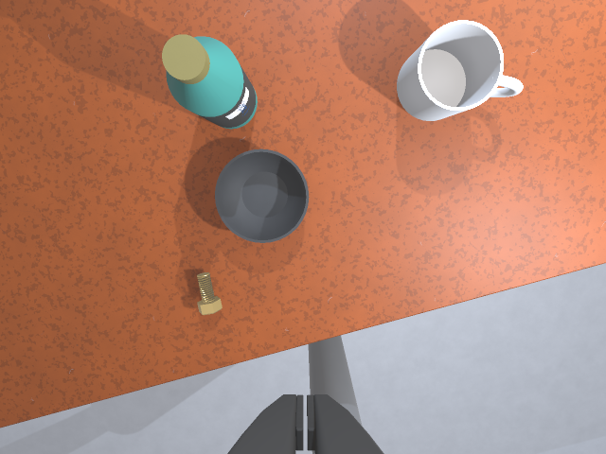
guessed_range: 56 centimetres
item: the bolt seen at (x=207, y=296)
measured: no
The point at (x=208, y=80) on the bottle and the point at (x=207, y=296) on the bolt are 25.5 centimetres apart.
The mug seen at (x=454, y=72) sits 41.8 centimetres from the camera.
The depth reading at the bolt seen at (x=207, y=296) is 44.2 centimetres.
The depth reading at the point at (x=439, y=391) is 144.4 centimetres.
